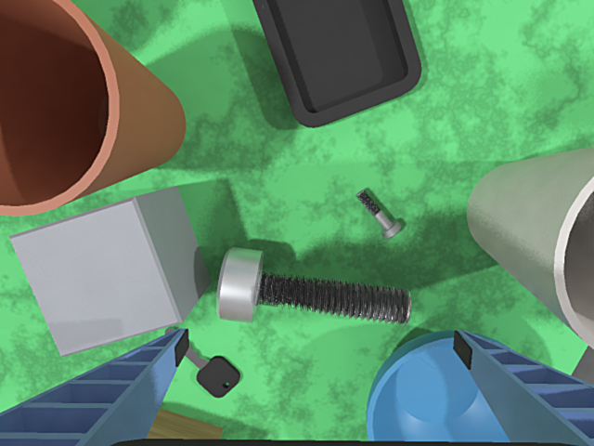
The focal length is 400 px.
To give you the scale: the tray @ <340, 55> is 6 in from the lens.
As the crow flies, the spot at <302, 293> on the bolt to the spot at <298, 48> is 4 in.
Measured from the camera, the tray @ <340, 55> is 6 in away.
